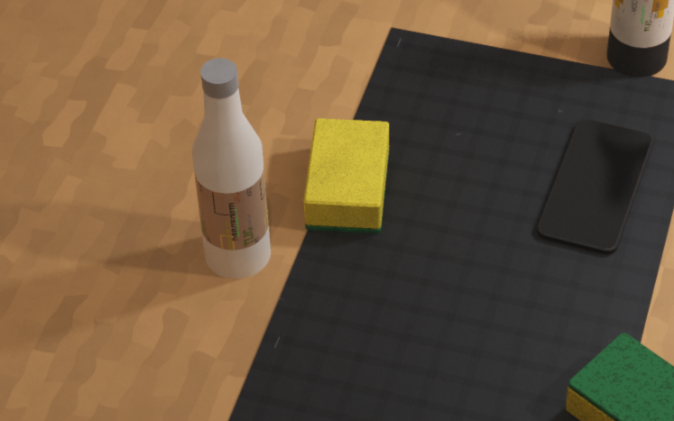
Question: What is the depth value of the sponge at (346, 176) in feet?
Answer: 5.5 ft

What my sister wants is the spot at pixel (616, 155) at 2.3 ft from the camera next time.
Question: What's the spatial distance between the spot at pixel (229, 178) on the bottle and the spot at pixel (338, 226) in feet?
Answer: 0.5 ft

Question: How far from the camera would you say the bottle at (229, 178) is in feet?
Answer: 5.1 ft

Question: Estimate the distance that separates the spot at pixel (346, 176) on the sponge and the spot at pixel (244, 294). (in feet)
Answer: 0.5 ft

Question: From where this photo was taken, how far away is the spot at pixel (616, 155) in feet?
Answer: 5.7 ft

